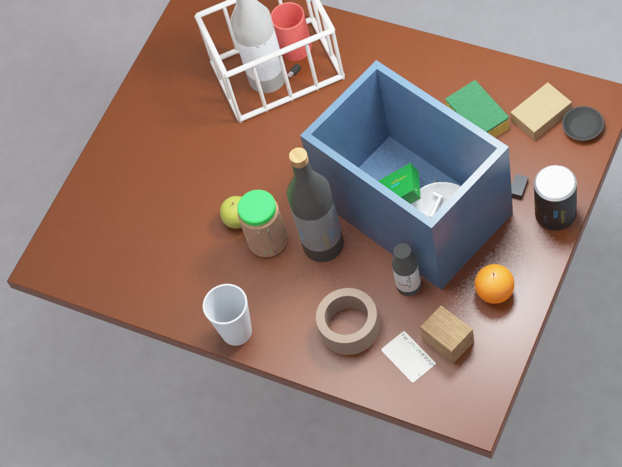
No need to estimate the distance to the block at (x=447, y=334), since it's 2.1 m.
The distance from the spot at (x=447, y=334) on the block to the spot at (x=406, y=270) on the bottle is 0.1 m.
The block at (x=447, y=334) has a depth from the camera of 2.1 m.
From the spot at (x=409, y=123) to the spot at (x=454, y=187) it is 0.1 m.
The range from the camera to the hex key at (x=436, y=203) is 2.2 m.
